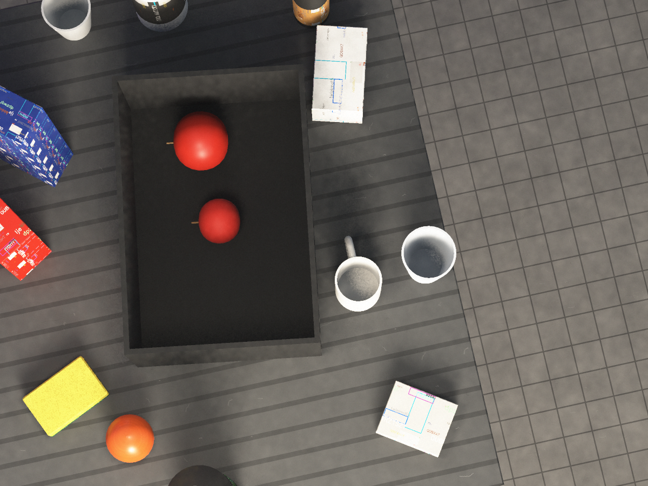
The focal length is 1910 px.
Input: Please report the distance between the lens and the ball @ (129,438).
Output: 2.61 m
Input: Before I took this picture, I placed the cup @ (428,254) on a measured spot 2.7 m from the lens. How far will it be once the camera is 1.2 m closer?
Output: 1.5 m
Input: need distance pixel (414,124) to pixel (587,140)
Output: 0.88 m
